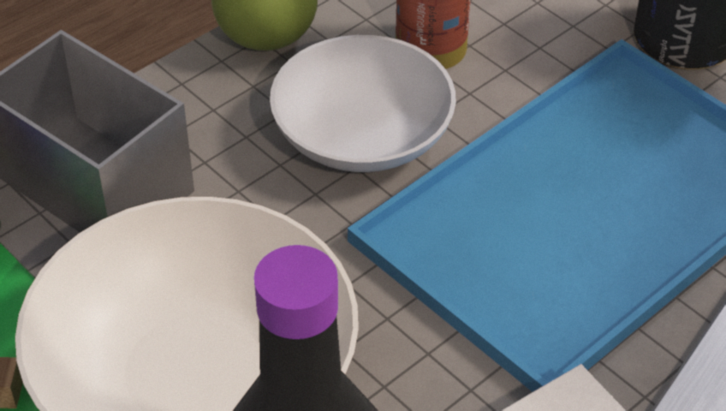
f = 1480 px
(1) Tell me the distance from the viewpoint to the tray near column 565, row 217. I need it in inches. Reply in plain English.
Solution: Depth: 37 inches.
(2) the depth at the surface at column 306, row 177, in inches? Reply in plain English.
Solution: The camera is 38 inches from the surface at column 306, row 177.
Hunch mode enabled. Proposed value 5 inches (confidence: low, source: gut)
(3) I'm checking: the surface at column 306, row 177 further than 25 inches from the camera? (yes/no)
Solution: yes
